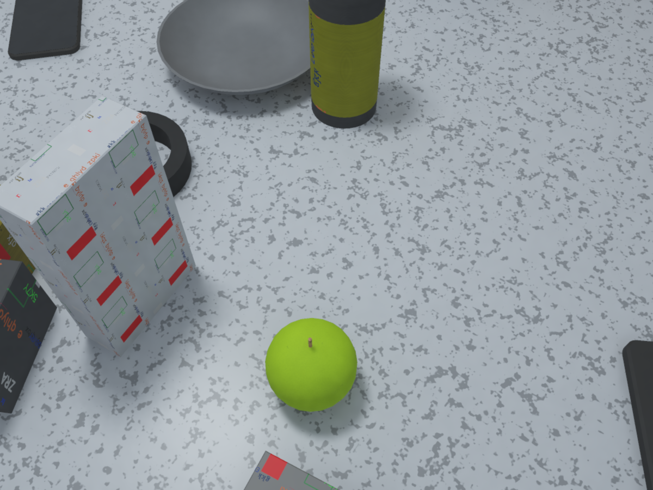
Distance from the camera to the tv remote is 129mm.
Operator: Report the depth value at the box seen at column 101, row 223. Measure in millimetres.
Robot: 379mm
